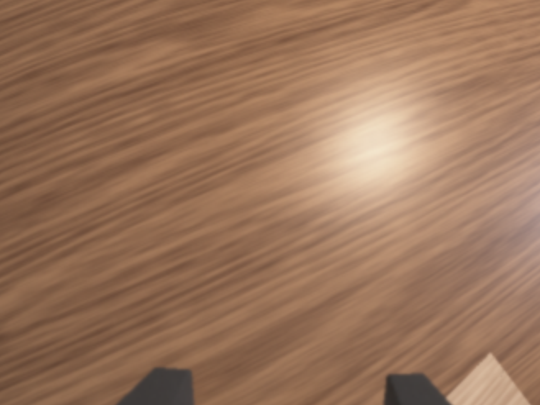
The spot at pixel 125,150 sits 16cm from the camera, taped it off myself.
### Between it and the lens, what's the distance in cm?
16

